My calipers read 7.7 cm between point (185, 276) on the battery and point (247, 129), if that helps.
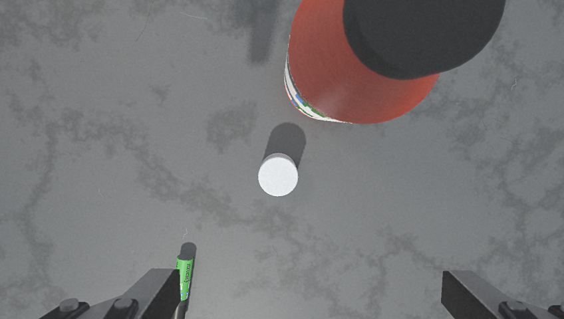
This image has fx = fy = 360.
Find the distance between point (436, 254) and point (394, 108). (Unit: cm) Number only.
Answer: 12.6
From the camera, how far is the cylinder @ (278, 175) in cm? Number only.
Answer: 15.8
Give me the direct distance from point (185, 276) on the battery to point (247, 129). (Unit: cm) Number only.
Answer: 7.7
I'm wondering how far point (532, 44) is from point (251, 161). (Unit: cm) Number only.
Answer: 14.3
